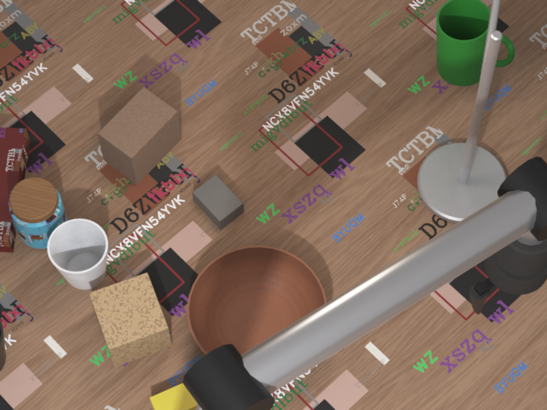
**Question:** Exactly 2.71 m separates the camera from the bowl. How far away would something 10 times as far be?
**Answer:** 27.1 m

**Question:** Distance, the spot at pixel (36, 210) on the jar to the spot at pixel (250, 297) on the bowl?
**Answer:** approximately 0.44 m

